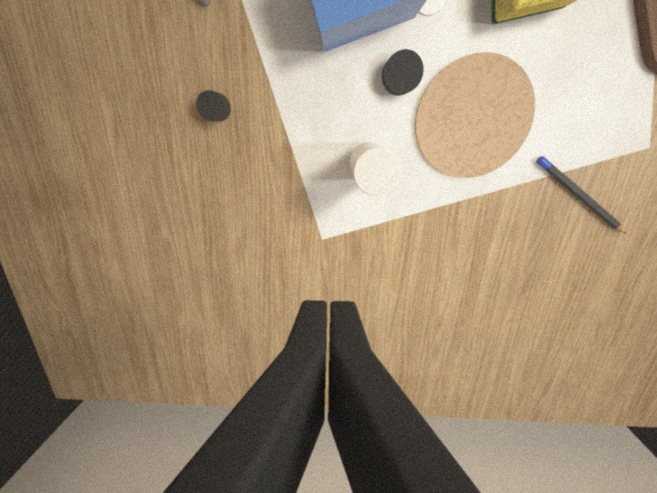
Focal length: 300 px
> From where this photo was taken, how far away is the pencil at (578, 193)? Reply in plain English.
It's about 28.4 centimetres away.
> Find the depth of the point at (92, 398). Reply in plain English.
About 41.4 centimetres.
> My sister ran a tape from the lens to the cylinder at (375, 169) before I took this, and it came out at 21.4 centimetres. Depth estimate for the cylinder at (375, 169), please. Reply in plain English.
I'll go with the given 21.4 centimetres.
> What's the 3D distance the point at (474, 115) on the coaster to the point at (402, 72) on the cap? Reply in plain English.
Straight line: 7.8 centimetres.
